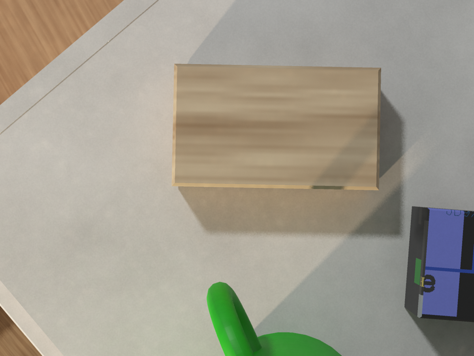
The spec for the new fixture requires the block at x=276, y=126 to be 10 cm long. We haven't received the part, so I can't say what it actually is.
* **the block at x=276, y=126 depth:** 35 cm
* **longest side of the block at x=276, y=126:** 9 cm
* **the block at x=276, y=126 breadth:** 5 cm
